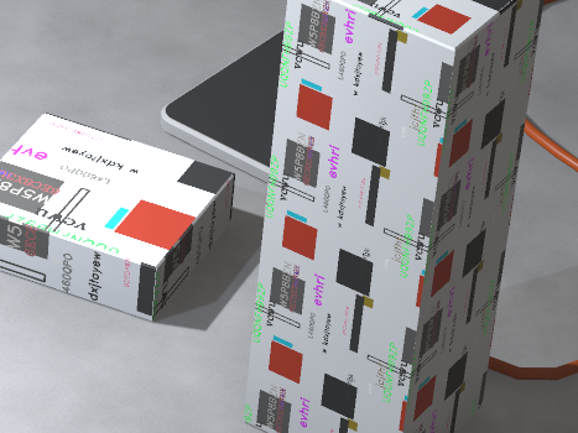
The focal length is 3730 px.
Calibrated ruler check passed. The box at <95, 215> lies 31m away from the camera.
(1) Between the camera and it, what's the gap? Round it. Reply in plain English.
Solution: Roughly 1.5m. The 31m figure must have the wrong number or unit.
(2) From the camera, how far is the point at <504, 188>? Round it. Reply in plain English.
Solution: It's about 1.4m away.
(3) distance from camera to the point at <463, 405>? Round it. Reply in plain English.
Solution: 1.5m, roughly.
